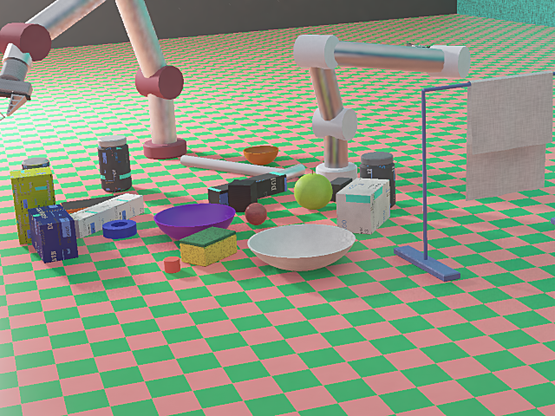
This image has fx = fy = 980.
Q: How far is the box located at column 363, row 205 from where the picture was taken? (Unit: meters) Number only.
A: 1.77
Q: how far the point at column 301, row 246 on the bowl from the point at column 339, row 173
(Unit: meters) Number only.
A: 0.44
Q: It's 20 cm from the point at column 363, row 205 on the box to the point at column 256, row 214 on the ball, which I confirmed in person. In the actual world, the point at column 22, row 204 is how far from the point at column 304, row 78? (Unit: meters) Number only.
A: 1.86
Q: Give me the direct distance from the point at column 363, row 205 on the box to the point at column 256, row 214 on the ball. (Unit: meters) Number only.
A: 0.2
